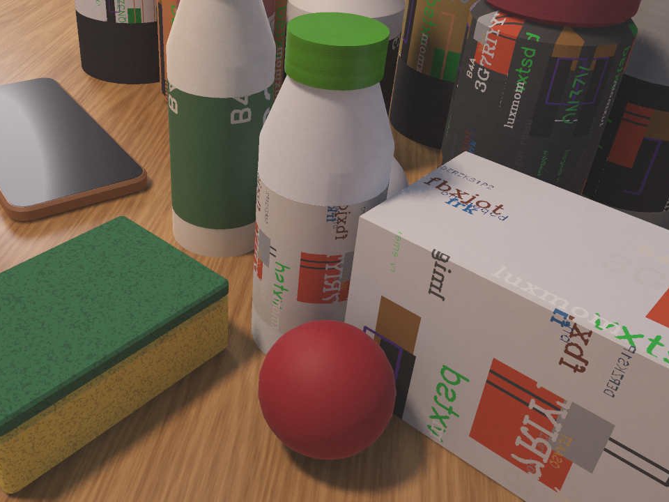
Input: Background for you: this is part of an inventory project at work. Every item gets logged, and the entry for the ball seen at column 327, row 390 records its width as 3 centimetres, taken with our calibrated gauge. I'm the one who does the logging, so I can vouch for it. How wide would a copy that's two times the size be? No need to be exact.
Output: 6 centimetres
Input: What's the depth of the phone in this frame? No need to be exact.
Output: 28 centimetres
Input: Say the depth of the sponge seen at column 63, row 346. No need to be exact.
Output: 16 centimetres
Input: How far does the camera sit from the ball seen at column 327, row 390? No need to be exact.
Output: 15 centimetres
